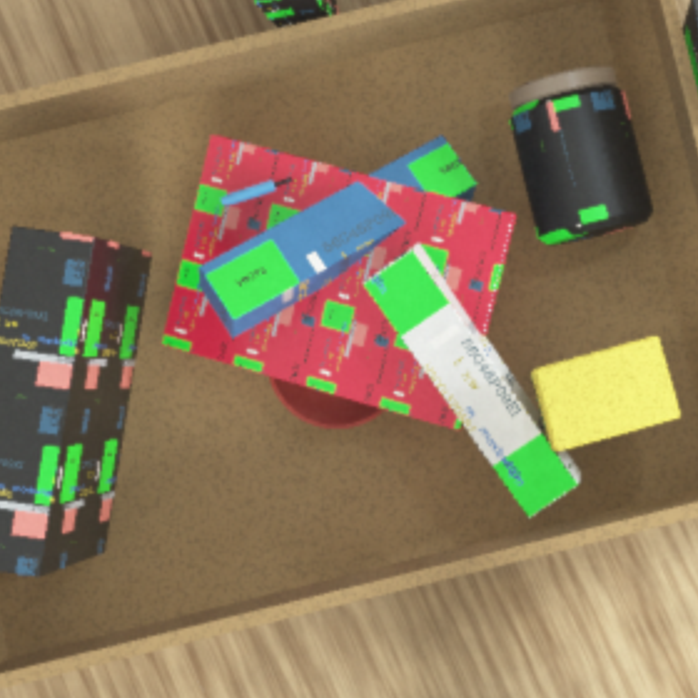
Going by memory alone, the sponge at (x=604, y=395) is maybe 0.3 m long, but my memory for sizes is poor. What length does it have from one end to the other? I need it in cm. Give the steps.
Distance from the camera ≈ 130.7 cm
Edge pixels: (542, 411), (667, 376)
Span in pixels = √((667 − 542)² + (411 − 376)²) = 130 px
Focal length ≈ 1880 px
Real span = distance from the camera × span in pixels ÷ focal length = 130.7 × 130 ÷ 1880 = 9.0 cm
